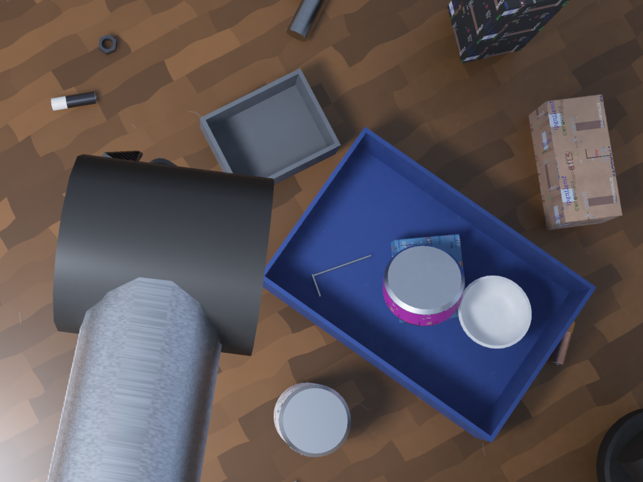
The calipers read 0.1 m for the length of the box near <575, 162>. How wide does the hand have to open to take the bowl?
0.05 m wide.
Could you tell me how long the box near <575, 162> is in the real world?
Using the given value, 0.1 m.
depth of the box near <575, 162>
It's 0.89 m away.
